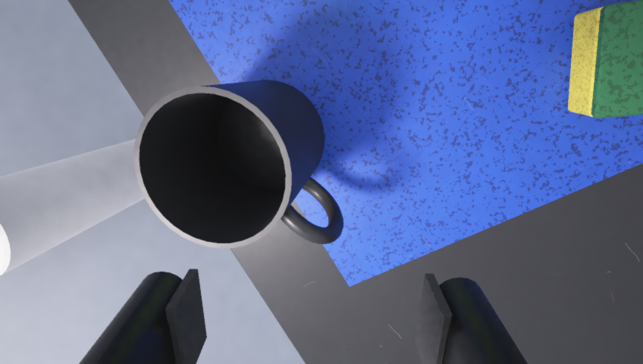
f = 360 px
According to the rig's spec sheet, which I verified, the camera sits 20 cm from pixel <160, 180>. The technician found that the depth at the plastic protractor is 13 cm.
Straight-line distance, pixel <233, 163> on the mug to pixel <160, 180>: 8 cm.
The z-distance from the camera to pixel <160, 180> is 20 cm.
